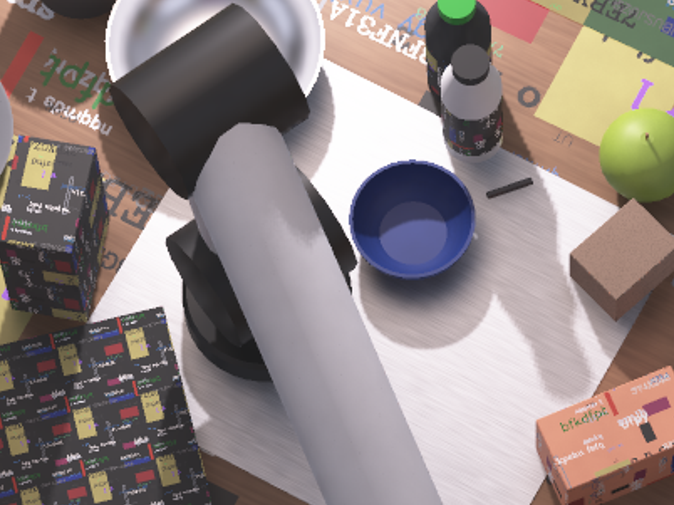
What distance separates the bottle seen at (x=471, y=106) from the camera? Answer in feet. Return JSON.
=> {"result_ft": 14.5}
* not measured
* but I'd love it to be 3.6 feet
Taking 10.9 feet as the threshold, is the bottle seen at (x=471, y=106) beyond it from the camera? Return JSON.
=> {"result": true}
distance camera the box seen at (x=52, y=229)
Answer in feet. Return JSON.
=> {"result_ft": 14.2}
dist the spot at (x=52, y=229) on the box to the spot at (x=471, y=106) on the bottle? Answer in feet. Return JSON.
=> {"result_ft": 1.1}
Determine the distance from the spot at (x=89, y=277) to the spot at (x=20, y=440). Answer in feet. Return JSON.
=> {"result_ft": 0.5}
